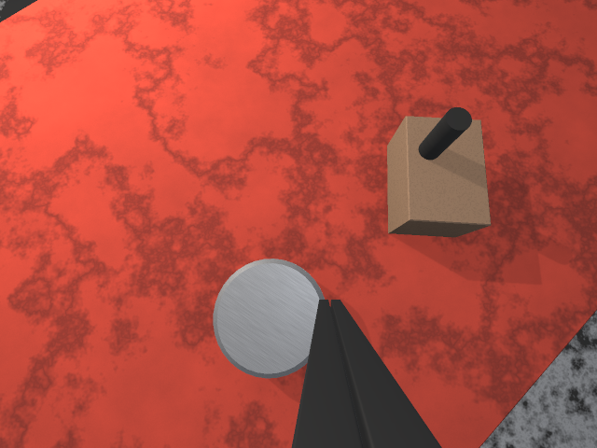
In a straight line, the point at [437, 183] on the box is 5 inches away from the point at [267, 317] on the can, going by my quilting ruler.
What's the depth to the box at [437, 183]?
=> It's 7 inches away.
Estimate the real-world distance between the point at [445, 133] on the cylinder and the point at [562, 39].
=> It comes to 8 inches.
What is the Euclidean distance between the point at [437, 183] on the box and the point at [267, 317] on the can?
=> You said it's 5 inches.
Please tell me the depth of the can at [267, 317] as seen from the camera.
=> 6 inches from the camera.
